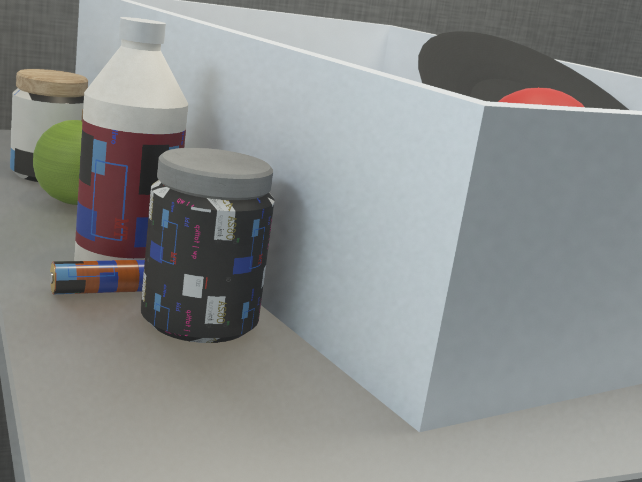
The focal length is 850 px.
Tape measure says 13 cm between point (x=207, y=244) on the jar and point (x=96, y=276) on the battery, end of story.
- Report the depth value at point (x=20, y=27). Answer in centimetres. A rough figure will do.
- That's 136 cm.
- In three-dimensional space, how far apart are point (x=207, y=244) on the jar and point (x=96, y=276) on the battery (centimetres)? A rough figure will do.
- 13 cm
